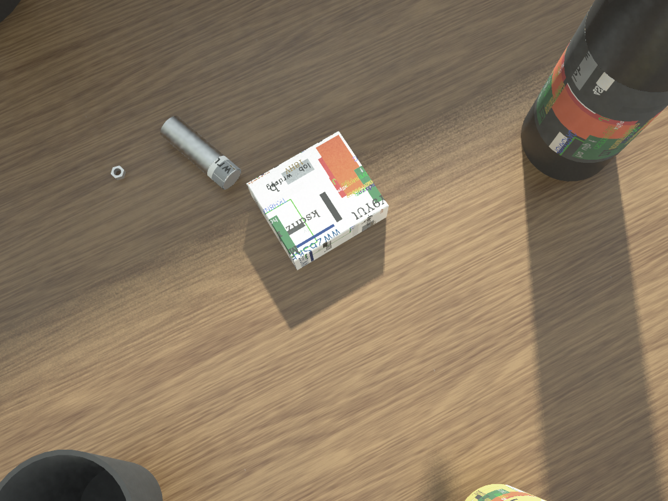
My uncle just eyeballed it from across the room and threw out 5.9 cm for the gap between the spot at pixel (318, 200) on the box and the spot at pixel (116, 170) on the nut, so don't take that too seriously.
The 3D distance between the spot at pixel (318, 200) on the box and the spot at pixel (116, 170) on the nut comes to 17.1 cm.
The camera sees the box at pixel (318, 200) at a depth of 49.6 cm.
